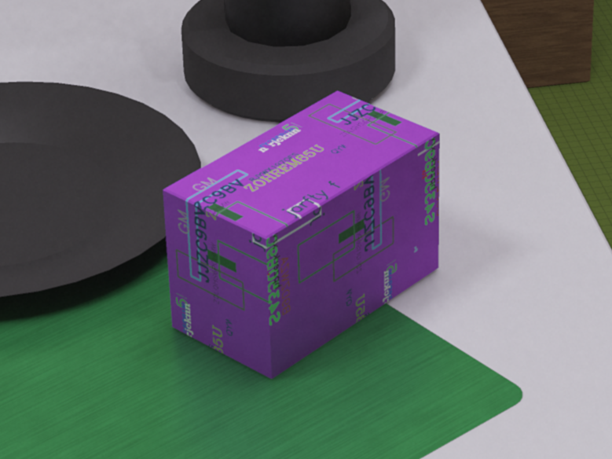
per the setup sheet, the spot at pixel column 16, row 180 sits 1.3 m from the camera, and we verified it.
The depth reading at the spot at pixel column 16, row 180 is 1.3 m.
